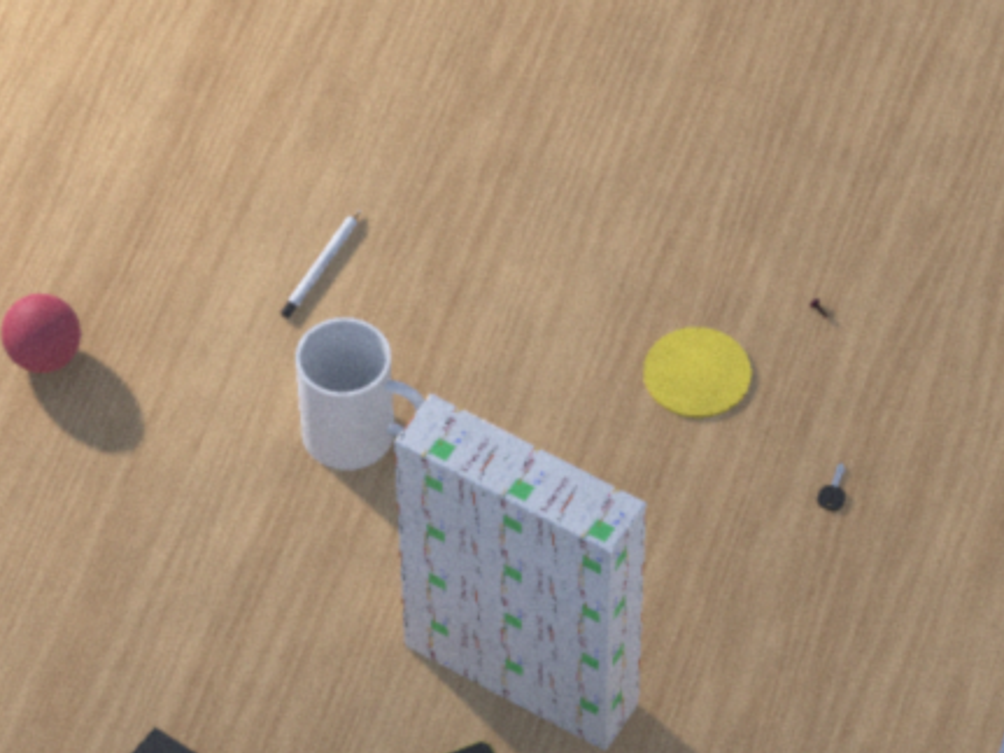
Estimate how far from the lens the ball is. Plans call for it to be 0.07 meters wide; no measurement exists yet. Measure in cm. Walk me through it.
Actual size ≈ 6.5 cm
Edges: (1, 333), (80, 333)
Size in the image = 80 - 1 = 79 px
Focal length ≈ 4430 px
Depth = focal length × actual size / size in the image = 4430 × 6.5 / 79 = 364.5 cm
